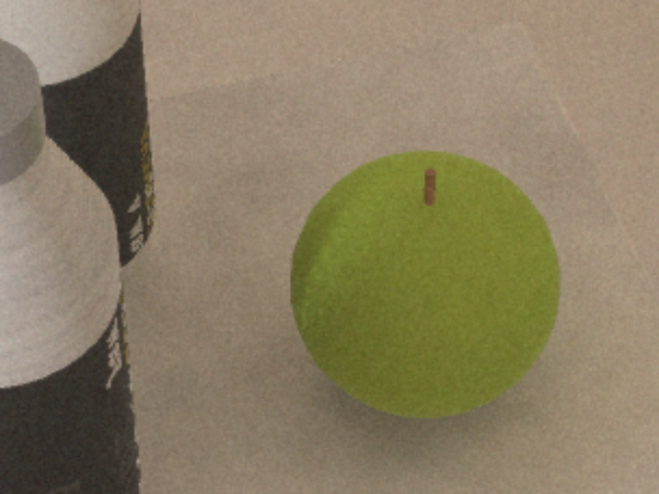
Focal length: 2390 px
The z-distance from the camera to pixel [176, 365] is 592 mm.
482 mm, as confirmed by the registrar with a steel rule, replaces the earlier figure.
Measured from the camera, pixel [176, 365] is 482 mm away.
